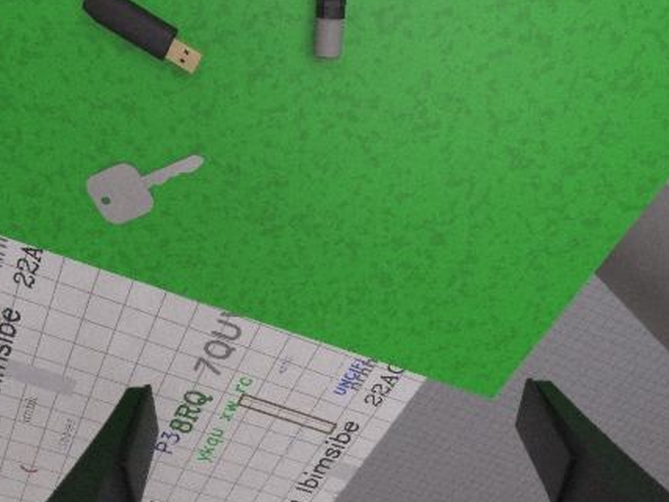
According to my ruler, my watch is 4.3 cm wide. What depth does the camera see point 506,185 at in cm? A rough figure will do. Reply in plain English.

The camera is 26 cm from point 506,185.

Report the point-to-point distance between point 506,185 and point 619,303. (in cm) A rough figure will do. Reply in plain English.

Somewhere around 94 cm.

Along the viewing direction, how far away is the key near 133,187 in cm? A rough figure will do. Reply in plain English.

The key near 133,187 sits about 24 cm away.

